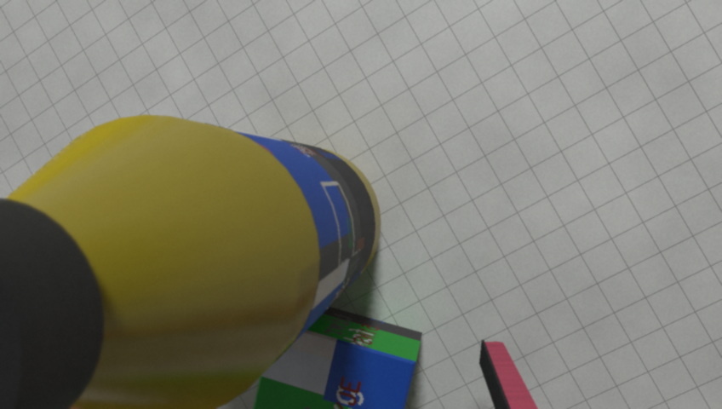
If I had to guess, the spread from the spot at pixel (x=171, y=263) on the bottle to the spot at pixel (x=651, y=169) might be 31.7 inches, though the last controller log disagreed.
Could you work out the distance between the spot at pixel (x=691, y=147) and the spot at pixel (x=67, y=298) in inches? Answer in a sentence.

The direct distance between the spot at pixel (x=691, y=147) and the spot at pixel (x=67, y=298) works out to 7.7 inches.

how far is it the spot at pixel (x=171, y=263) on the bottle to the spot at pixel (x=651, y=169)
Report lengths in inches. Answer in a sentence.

The segment joining the spot at pixel (x=171, y=263) on the bottle and the spot at pixel (x=651, y=169) has a length of 6.8 inches.

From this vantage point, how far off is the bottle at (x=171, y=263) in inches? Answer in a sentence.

Measured from the camera, the bottle at (x=171, y=263) is 3.1 inches away.

